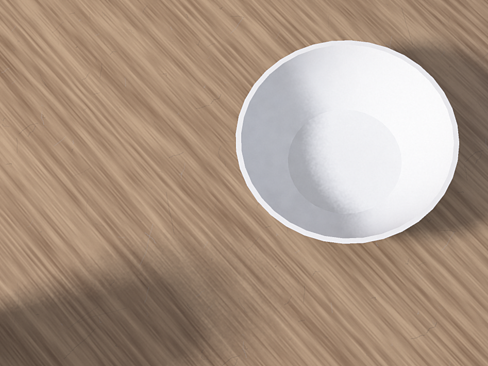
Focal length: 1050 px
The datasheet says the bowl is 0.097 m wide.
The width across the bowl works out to 0.097 m.
